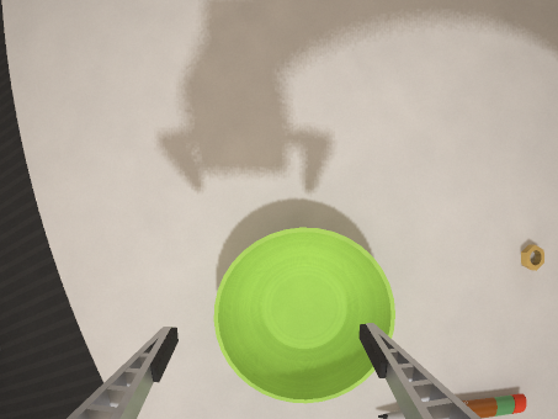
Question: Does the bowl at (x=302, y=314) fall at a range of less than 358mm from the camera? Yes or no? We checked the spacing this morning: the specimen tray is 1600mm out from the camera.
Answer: yes

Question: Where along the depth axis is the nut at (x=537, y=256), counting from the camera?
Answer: around 277mm

